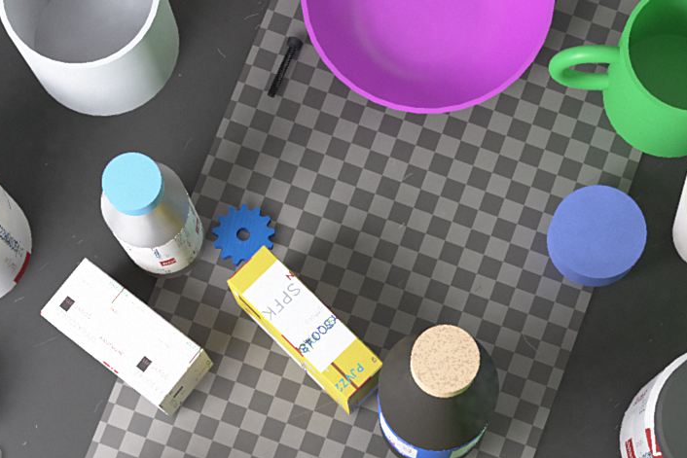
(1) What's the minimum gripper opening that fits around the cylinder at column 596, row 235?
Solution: Roughly 2.1 in
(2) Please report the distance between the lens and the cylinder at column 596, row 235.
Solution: Roughly 37 in
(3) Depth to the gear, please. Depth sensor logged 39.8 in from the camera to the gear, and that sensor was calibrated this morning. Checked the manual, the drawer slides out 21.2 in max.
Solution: 39.8 in
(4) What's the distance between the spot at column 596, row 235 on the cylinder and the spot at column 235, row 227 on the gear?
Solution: Roughly 8.7 in
